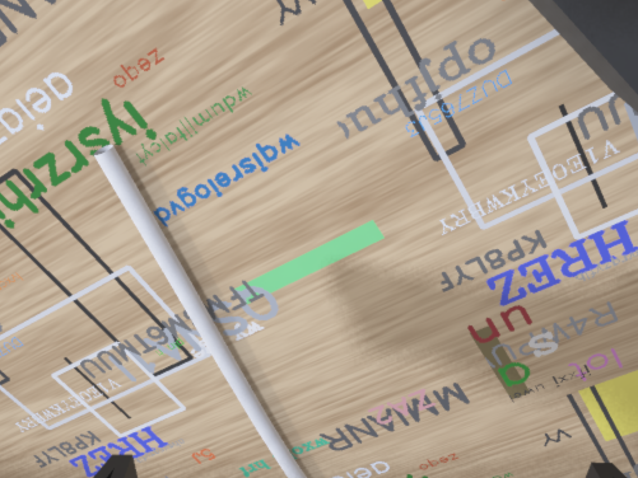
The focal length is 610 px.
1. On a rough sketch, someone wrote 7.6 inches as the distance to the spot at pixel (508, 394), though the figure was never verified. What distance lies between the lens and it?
9.8 inches
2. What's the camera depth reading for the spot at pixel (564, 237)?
8.2 inches
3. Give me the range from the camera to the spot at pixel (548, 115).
7.3 inches
